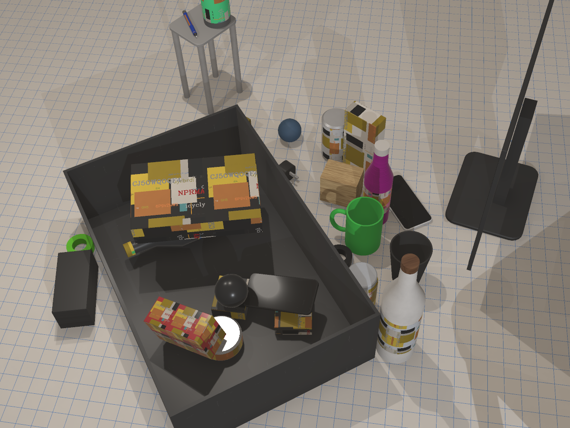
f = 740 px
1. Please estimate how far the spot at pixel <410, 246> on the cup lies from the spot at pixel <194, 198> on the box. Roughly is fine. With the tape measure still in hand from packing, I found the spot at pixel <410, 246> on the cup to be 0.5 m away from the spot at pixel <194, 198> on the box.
0.5 m
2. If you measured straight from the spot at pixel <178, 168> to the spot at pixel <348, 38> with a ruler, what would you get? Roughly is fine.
0.8 m
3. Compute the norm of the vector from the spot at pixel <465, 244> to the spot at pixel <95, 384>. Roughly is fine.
0.9 m
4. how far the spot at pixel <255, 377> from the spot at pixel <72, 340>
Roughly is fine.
0.5 m
